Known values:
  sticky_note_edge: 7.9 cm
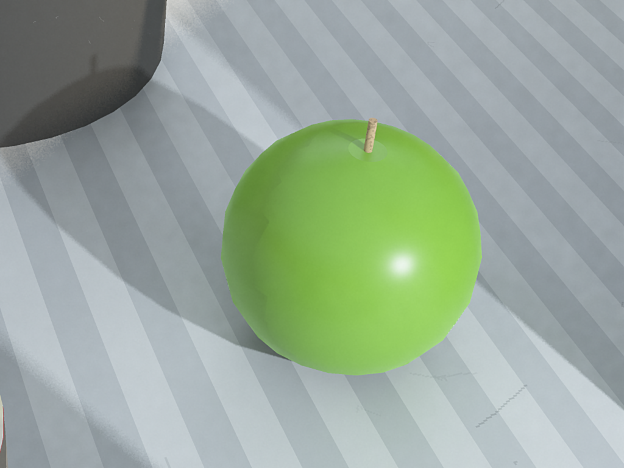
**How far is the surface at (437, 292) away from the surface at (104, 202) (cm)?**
Approximately 14.2 centimetres.

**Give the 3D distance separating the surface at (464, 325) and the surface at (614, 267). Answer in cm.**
Approximately 6.8 centimetres.

